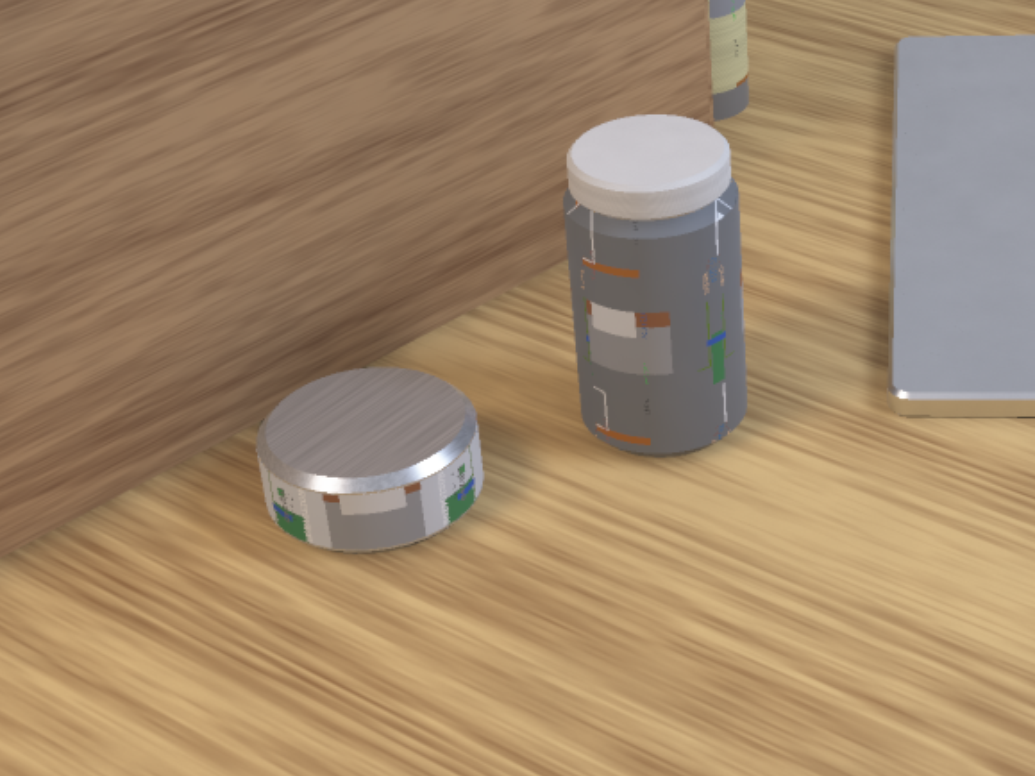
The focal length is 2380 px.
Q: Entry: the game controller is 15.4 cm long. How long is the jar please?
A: about 13.3 cm
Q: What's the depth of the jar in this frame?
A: about 89.3 cm
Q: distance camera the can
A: about 89.1 cm
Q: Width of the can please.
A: about 8.2 cm
